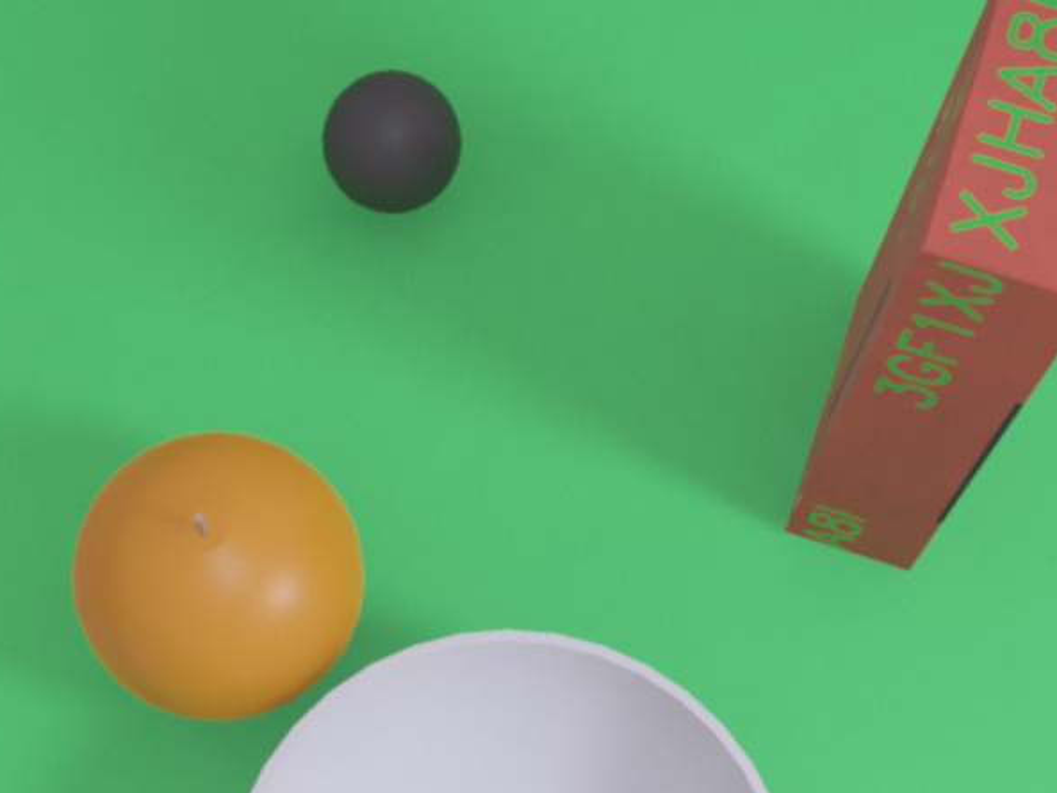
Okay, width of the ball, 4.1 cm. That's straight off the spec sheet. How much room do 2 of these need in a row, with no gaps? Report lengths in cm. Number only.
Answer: 8.2
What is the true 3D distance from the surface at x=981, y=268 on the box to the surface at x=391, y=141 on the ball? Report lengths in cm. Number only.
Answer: 22
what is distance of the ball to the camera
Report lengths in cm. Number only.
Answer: 59.1
